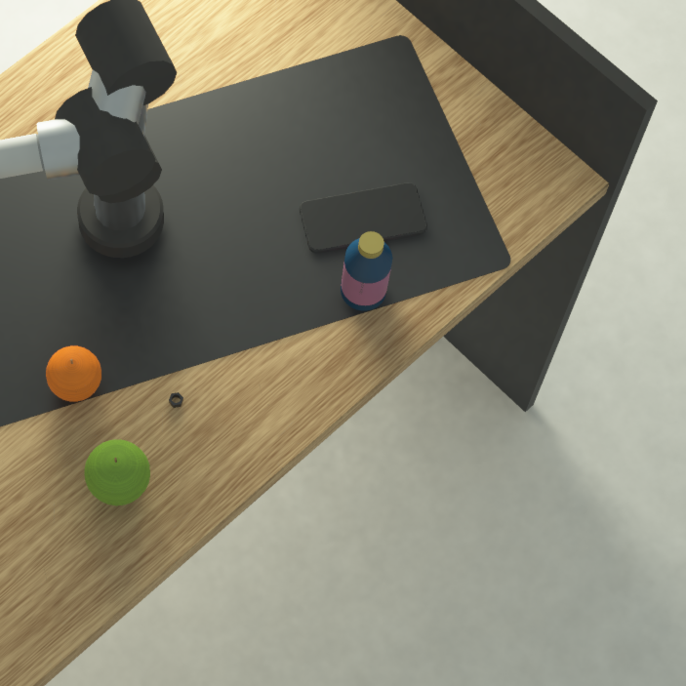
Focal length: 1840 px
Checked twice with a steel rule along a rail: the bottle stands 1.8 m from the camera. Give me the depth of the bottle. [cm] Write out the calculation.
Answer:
Depth = 180.0 cm, as given
There's nothing to calculate: the depth is 180.0 cm.
